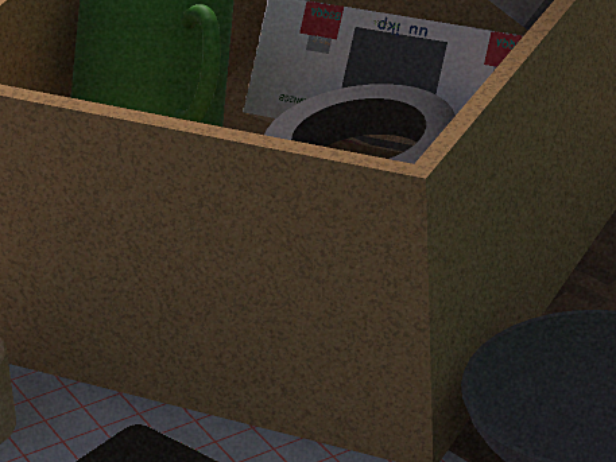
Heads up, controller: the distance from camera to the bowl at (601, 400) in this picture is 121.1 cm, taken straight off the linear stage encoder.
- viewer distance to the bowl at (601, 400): 121.1 cm.
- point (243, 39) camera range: 155.2 cm.
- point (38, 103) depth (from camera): 116.9 cm.
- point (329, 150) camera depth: 111.4 cm.
